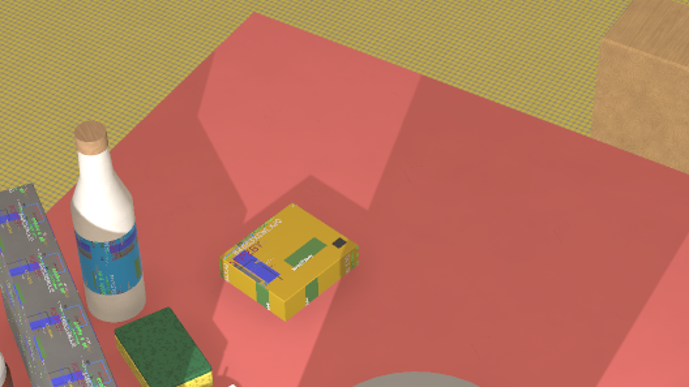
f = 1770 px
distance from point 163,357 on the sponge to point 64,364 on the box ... 0.7 ft.
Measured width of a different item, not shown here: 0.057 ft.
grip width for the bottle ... 0.2 ft.
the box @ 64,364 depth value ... 5 ft.
